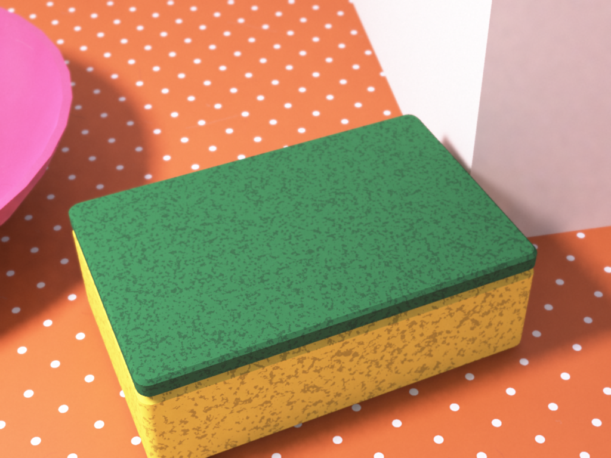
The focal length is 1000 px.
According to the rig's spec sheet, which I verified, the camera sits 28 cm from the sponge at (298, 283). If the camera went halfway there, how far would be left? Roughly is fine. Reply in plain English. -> That comes to 14 cm.
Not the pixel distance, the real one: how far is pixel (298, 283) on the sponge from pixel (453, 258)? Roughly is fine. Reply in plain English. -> Straight line: 5 cm.
